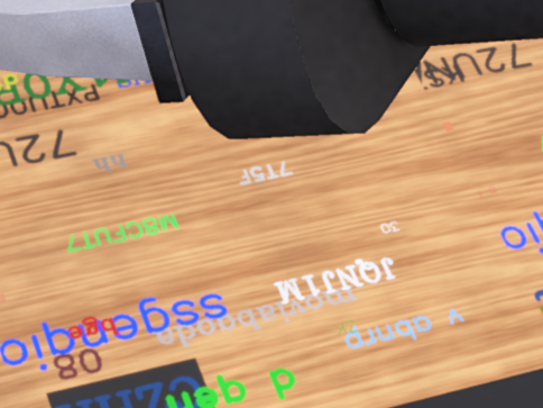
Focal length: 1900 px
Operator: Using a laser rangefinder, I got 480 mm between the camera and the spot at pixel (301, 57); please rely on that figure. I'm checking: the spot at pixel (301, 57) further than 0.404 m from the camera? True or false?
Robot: true
